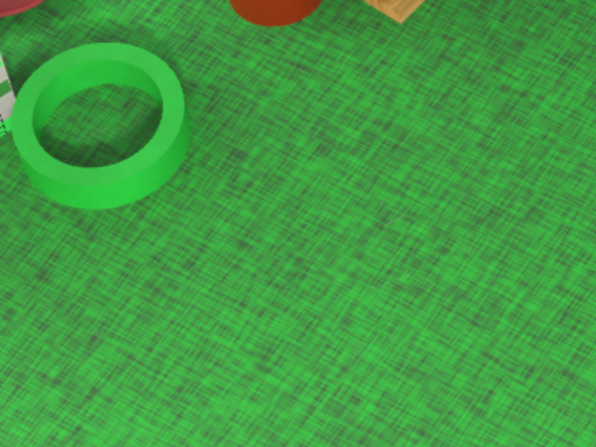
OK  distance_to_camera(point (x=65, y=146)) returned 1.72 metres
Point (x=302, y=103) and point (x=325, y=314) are 0.13 metres apart.
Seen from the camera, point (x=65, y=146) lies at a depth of 1.72 metres.
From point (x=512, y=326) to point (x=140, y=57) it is 0.25 metres.
